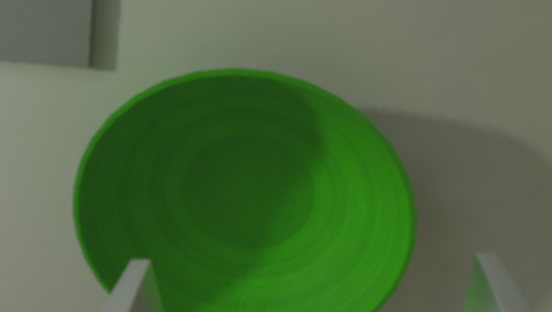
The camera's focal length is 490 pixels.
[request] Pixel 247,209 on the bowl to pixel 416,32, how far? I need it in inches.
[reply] ~5.4 inches
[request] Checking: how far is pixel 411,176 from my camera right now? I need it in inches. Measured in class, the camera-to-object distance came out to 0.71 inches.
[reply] About 11 inches, going by the photo. Is 0.71 inches a typo?
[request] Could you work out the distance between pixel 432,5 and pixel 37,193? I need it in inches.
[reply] ~10.2 inches
